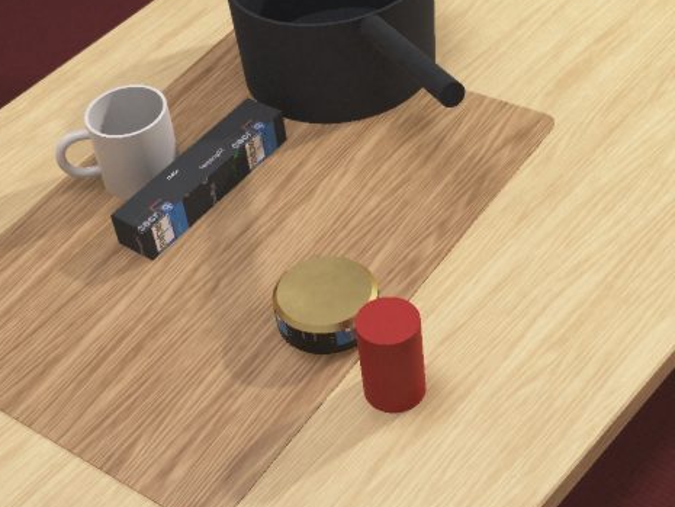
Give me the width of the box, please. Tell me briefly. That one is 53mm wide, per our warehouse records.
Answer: Using the given value, 53mm.
